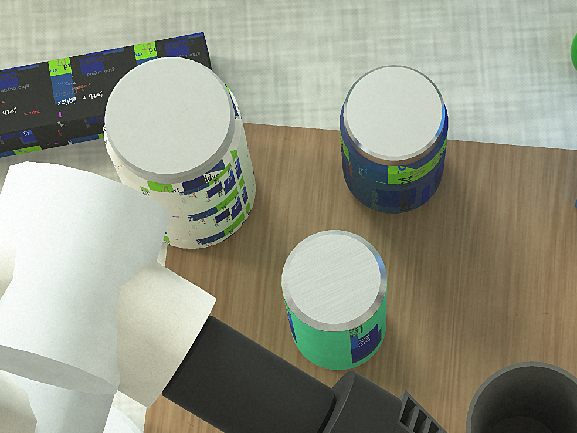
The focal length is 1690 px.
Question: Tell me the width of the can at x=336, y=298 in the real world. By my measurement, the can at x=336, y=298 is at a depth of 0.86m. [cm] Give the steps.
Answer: Distance from the camera ~ 86.0 cm, as given
Edge pixels: (284, 300), (386, 300)
Size in pixels = 386 - 284 = 102 px
Physical size = distance from the camera * size in pixels / focal length = 86.0 * 102 / 1690 = 5.2 cm
